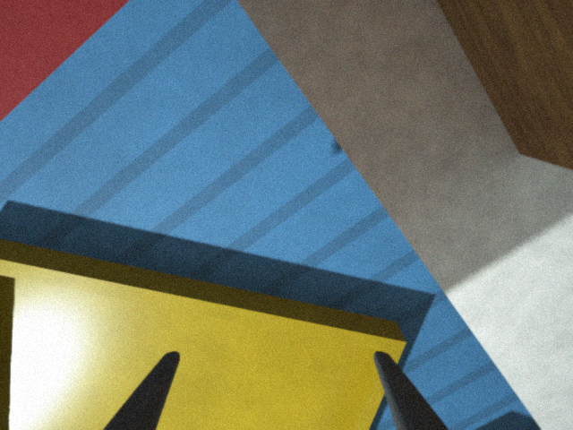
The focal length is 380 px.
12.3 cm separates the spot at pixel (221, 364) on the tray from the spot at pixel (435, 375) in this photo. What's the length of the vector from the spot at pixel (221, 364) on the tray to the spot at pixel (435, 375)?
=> 12.3 cm, as you mentioned.
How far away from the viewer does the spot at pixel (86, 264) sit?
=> That's 18.4 cm.
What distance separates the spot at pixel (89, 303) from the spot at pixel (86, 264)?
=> Straight line: 2.5 cm.
